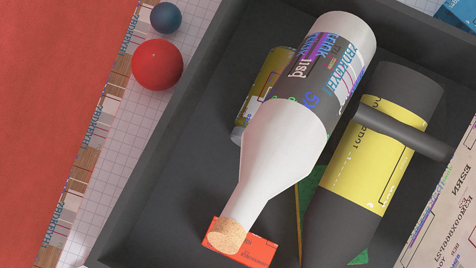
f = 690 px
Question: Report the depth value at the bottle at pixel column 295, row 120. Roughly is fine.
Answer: The depth is 65 centimeters.

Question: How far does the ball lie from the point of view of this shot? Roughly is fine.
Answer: Approximately 83 centimeters.

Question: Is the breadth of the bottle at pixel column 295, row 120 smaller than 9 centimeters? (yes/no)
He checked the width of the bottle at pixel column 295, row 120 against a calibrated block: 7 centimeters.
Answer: Yes.

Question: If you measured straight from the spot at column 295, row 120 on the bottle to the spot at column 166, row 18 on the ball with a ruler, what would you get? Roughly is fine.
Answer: I get 25 centimeters.

